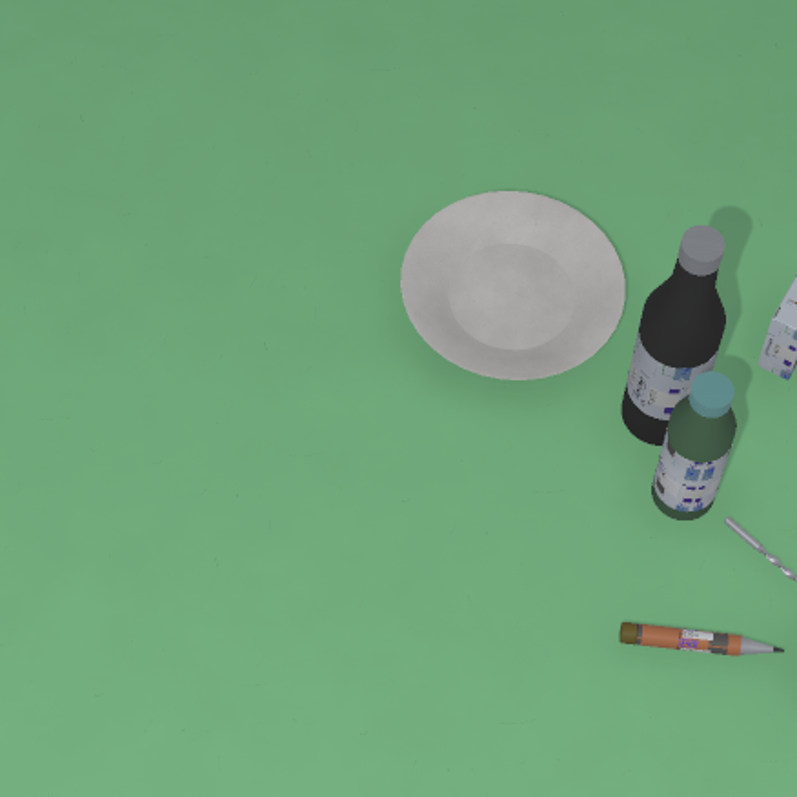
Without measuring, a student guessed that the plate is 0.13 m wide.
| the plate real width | 0.17 m |
